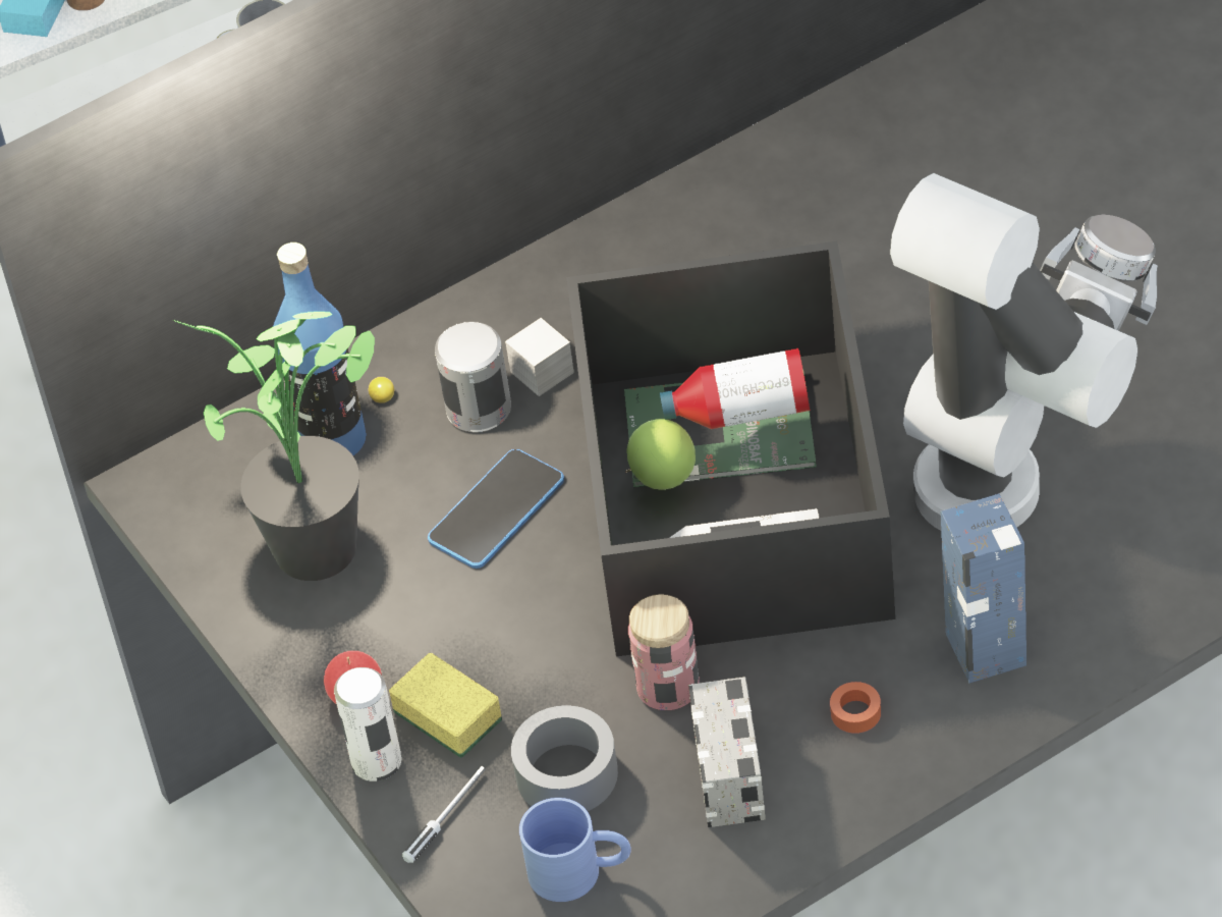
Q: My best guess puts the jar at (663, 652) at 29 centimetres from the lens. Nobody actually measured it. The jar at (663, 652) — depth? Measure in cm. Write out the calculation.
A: Actual size: about 6.4 cm
Opposite edges: (633, 656), (694, 648)
Apparent size = sqrt((694 - 633)^2 + (656 - 648)^2) = 62 px
Focal length: about 3890 px
Distance = focal length * actual size / apparent size = 3890 * 6.4 / 62 = 401.5 cm
